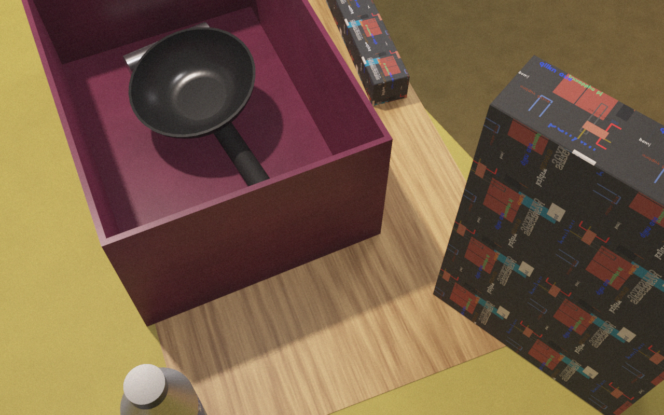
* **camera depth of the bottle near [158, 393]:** 0.522 m.
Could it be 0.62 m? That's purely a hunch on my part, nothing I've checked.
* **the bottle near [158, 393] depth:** 0.522 m.
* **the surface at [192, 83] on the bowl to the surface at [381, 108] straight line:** 0.224 m.
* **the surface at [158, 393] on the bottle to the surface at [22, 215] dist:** 0.363 m.
